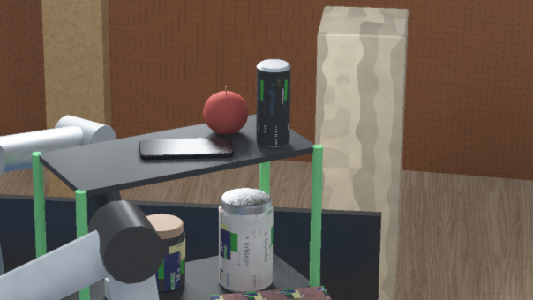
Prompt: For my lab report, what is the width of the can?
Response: 0.05 metres

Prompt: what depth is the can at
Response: 3.01 metres

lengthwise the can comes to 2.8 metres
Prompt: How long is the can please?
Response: It looks closer to 0.14 metres, so I'd double-check that 2.8 metres.

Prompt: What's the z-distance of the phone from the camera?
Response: 3.02 metres

